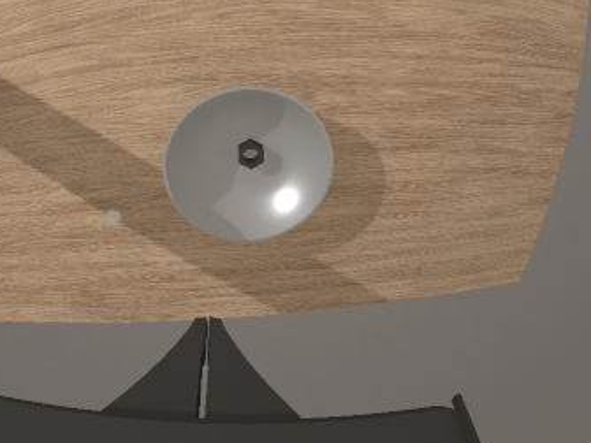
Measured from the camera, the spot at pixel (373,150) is 44.9 centimeters away.
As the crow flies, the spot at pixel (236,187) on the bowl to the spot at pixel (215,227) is 5.1 centimeters.
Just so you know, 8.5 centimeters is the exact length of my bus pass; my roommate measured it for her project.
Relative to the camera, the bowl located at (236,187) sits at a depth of 44.3 centimeters.
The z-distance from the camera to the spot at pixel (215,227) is 42.7 centimeters.
